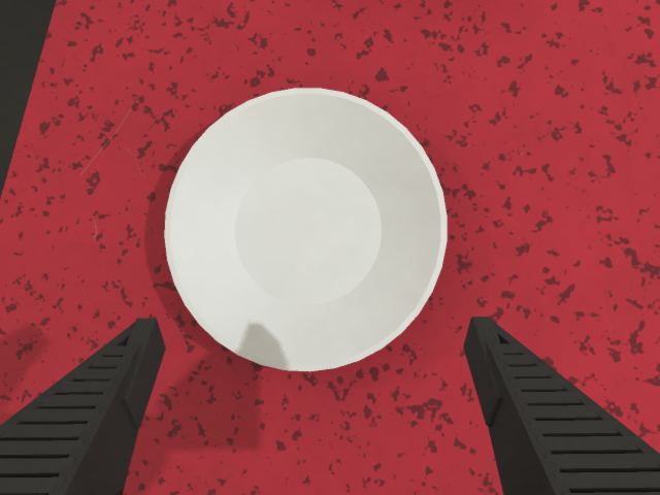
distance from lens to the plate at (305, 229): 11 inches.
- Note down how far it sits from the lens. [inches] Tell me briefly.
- 11 inches.
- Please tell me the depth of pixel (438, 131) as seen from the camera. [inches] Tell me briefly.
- Depth: 11 inches.
